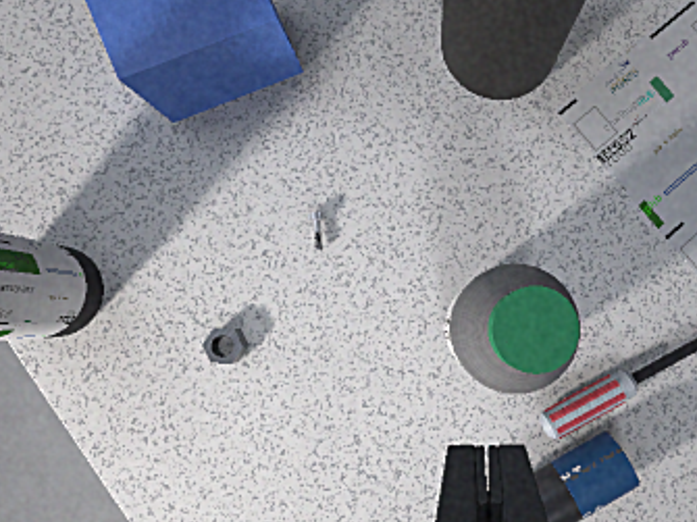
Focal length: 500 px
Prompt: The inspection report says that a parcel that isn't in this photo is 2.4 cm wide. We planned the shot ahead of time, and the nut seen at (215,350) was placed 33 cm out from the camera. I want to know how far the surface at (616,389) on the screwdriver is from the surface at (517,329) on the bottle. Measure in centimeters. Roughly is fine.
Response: 15

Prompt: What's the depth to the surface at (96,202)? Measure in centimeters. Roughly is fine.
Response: 36

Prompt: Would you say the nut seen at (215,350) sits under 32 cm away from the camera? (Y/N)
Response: N.

